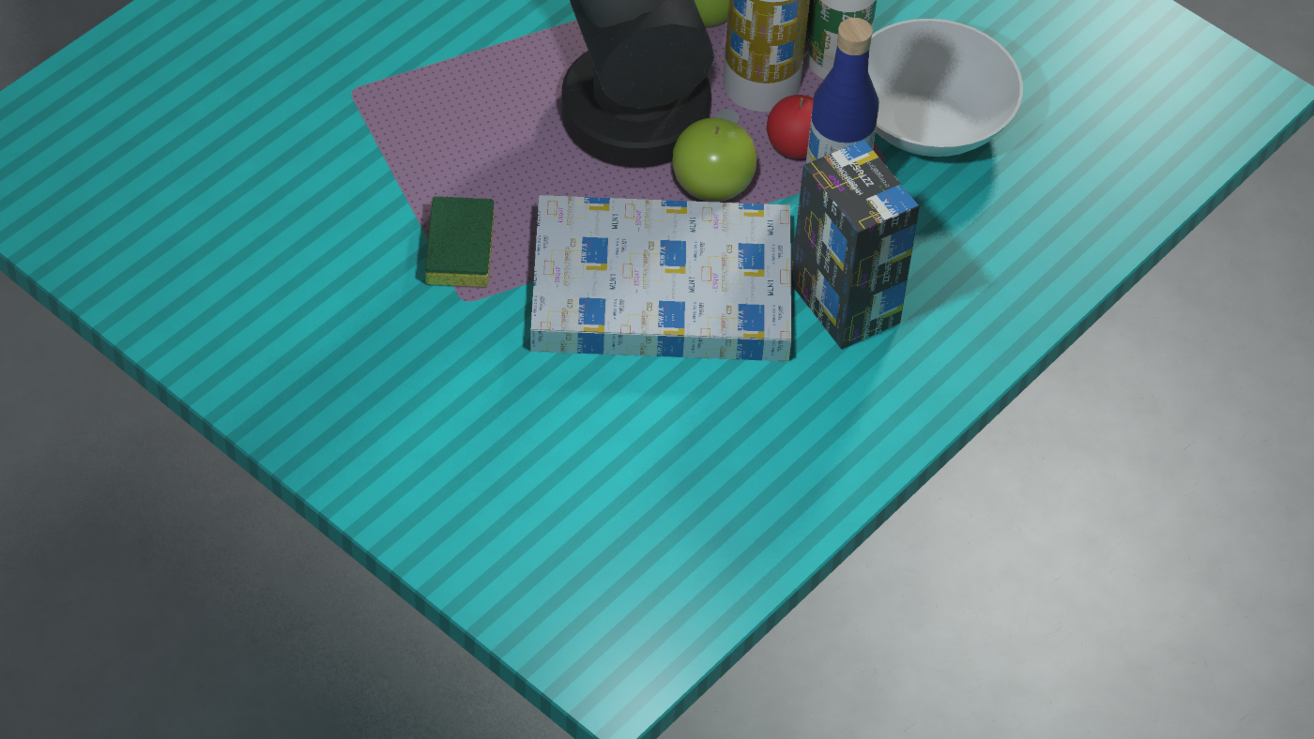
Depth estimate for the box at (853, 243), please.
Maybe 2.51 metres.

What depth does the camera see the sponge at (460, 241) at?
It's about 2.66 metres away.

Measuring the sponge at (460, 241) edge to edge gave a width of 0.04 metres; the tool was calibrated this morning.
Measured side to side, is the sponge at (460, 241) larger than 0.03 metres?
Yes.

